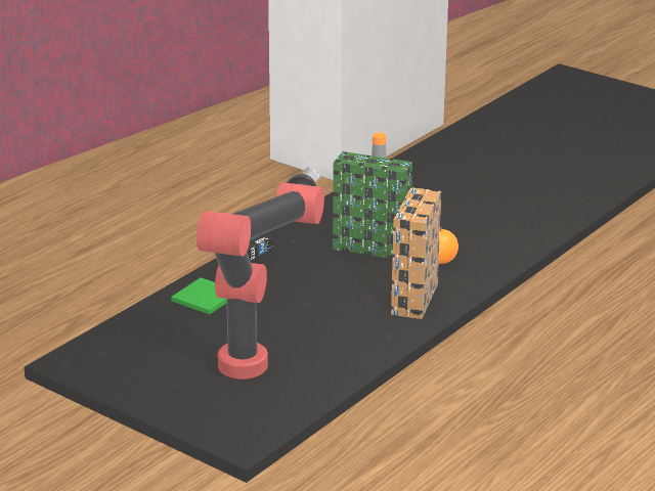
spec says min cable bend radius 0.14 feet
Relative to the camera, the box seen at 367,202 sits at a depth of 12 feet.
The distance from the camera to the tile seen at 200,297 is 11 feet.
